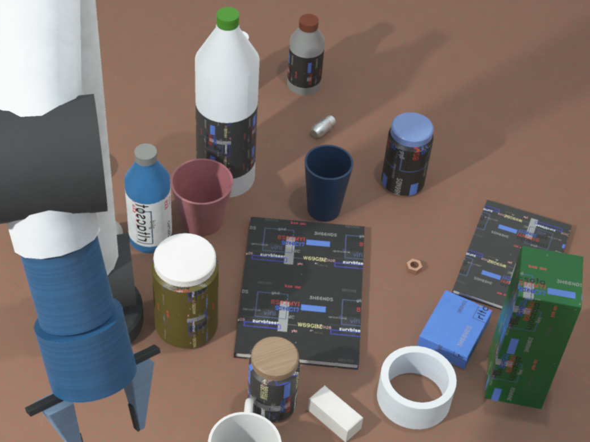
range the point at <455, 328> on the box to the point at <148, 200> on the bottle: 0.44 m
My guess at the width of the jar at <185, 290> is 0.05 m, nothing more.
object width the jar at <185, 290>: 0.08 m
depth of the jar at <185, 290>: 1.47 m
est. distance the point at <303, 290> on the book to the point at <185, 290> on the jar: 0.22 m
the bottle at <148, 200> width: 0.06 m
